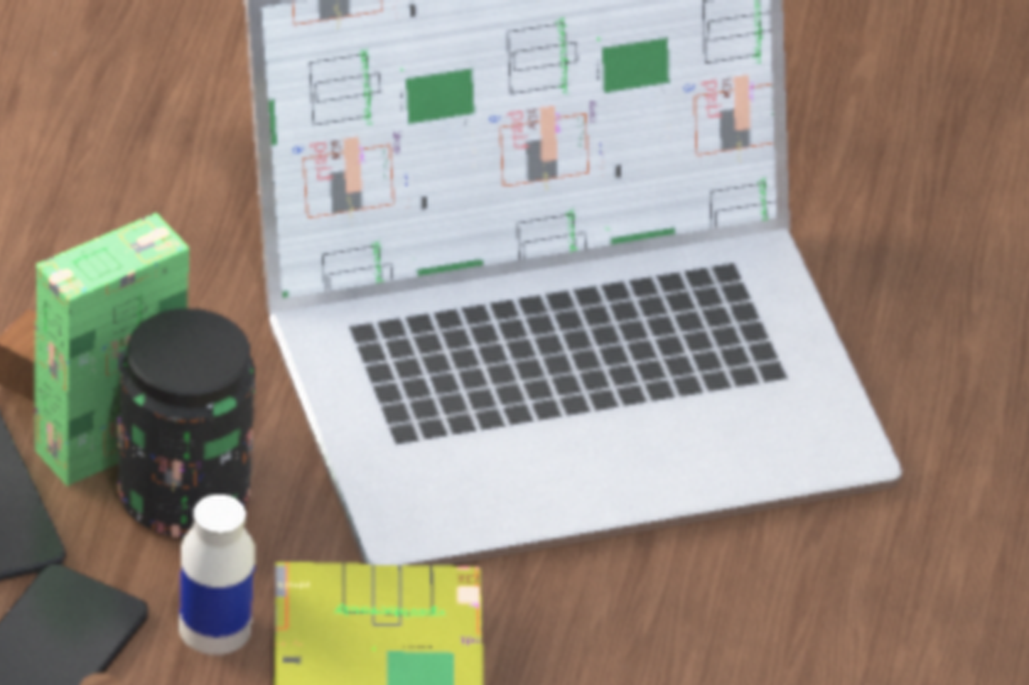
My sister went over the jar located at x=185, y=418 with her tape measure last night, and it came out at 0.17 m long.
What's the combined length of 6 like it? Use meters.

That would be 1.02 m.

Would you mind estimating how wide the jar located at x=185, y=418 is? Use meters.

0.09 m wide.

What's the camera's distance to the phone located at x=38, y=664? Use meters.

The camera is 4.4 m from the phone located at x=38, y=664.

